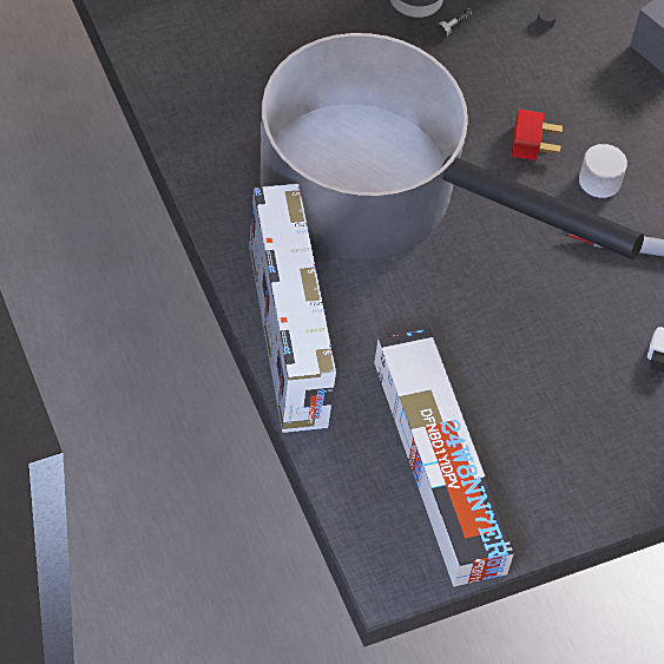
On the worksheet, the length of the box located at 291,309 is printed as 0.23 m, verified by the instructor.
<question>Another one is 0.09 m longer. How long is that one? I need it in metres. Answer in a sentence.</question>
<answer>That would be 0.32 m.</answer>
